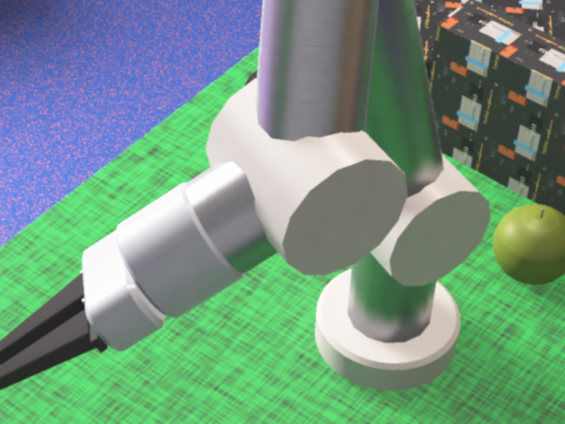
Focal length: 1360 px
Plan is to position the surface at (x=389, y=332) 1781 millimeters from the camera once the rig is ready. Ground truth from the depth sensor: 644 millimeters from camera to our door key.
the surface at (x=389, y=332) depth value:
1129 millimeters
